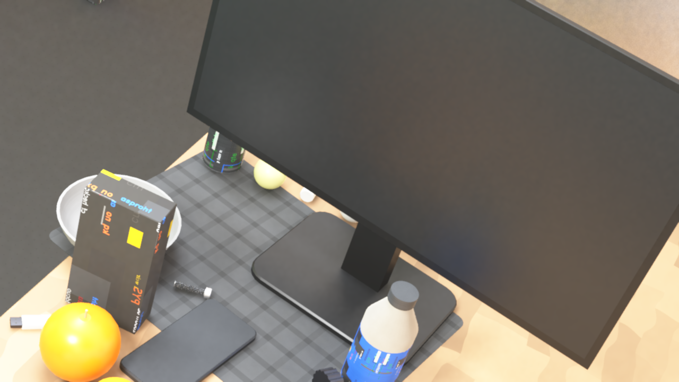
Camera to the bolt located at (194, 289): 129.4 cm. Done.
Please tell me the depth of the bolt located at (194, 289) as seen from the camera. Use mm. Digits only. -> 1294
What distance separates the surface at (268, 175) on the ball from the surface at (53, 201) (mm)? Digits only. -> 1411
